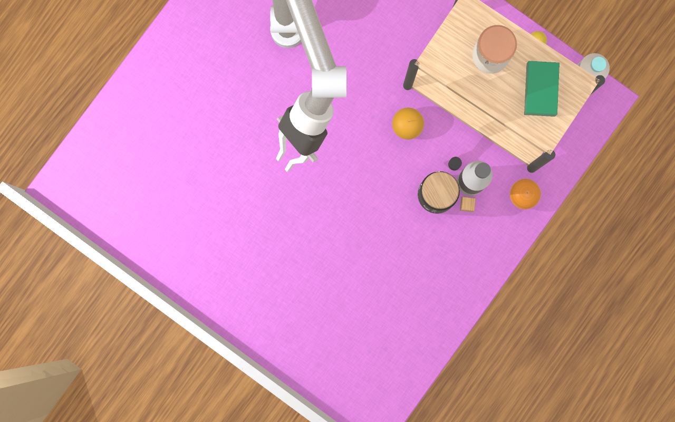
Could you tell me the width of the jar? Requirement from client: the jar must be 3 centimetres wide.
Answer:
about 9 centimetres
